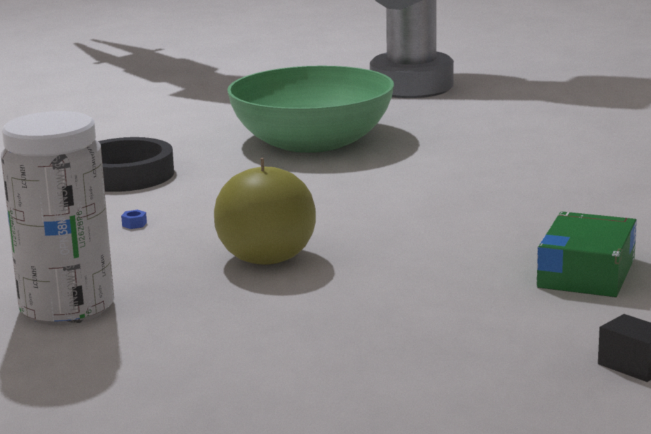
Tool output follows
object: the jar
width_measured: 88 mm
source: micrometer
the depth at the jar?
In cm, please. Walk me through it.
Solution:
Physical size = 8.8 cm (given)
Edges: (8, 222), (106, 213)
Size in pixels = √((106 - 8)² + (222 - 213)²) = 98 px
Focal length ≈ 1320 px
Distance from the camera = focal length · physical size / size in pixels = 1320 · 8.8 / 98 = 118.5 cm
